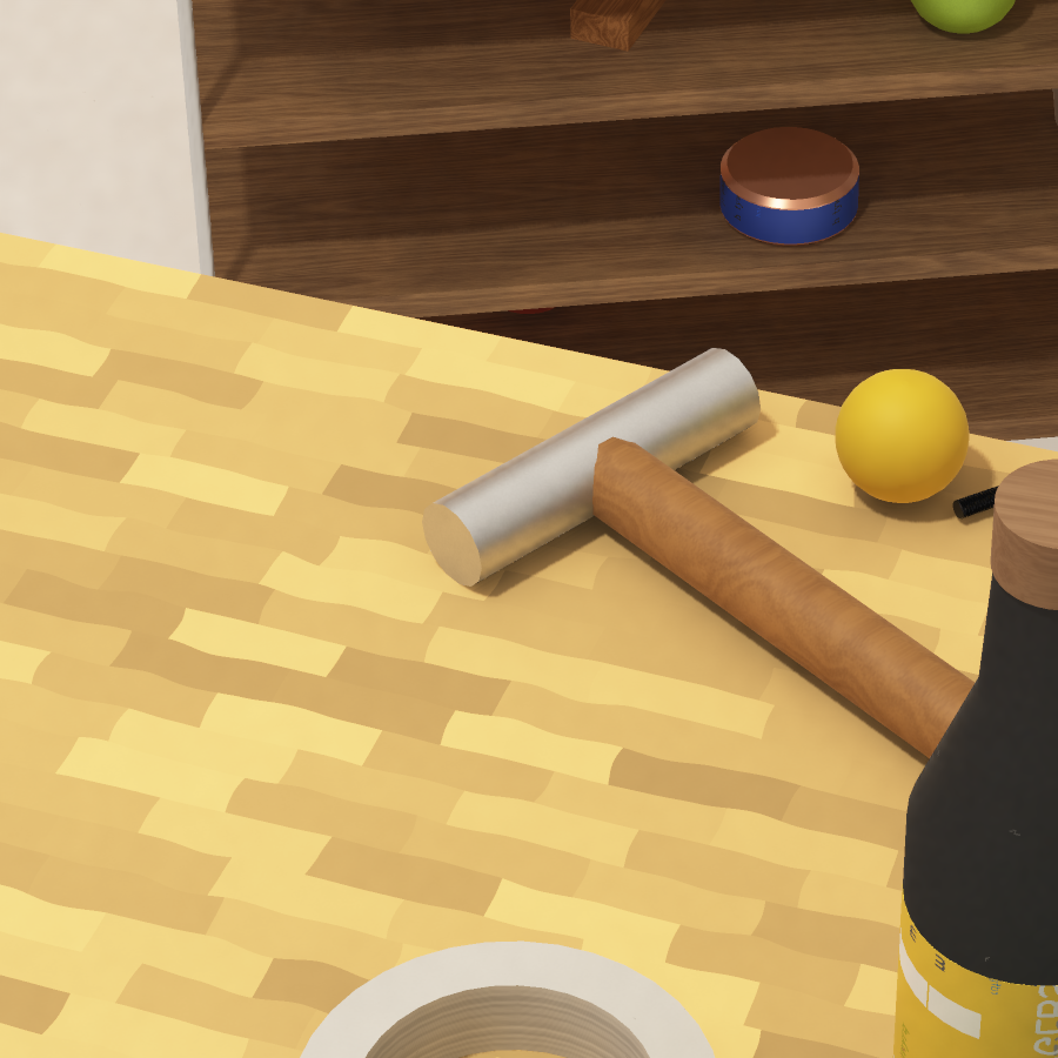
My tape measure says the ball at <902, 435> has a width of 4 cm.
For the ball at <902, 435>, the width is 4 cm.
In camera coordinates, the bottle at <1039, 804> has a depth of 93 cm.
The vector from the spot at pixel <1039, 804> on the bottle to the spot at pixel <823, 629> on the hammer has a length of 26 cm.
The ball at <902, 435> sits 123 cm from the camera.
